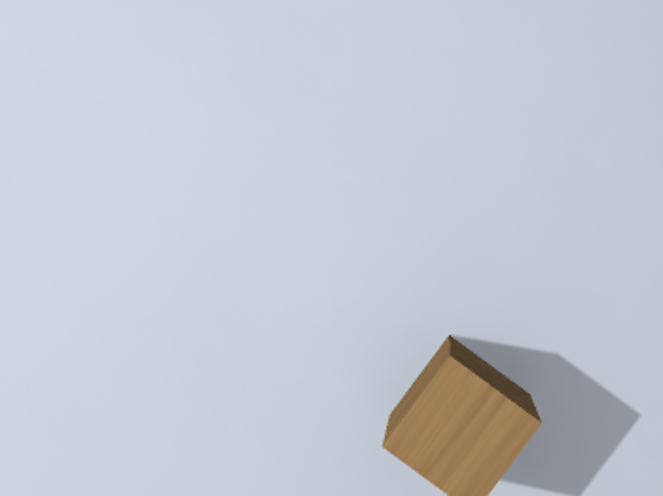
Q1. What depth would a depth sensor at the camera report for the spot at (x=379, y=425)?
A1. approximately 24.6cm

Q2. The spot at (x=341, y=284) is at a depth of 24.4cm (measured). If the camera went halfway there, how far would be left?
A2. 12.2cm

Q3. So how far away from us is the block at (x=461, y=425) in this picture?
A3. approximately 21.2cm

